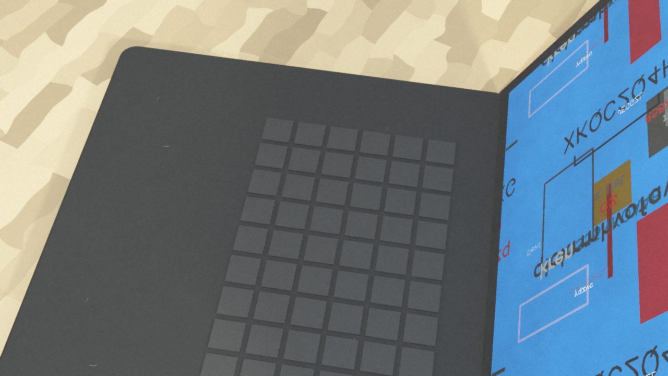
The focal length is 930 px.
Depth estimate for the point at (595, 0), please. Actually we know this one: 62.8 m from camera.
Roughly 62.8 centimeters. The 62.8 m figure must have the wrong number or unit.

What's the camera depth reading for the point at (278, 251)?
Roughly 49.3 centimeters from the viewpoint.

